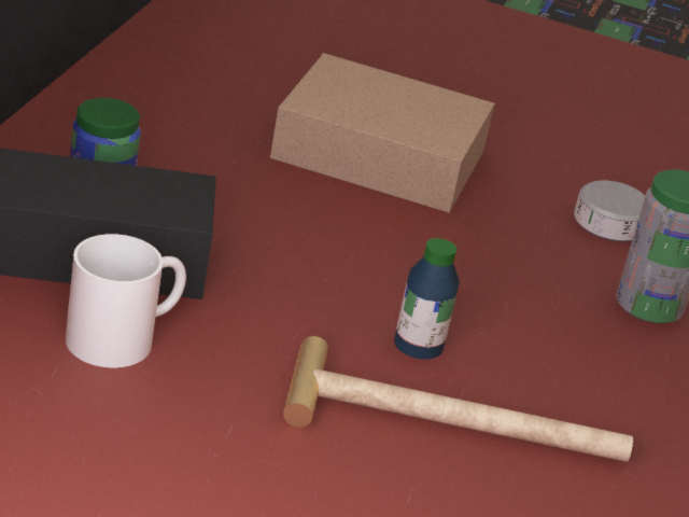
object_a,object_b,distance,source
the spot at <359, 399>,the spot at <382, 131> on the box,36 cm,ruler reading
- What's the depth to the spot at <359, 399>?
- 135 cm
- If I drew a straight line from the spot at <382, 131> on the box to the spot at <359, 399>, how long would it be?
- 36 cm
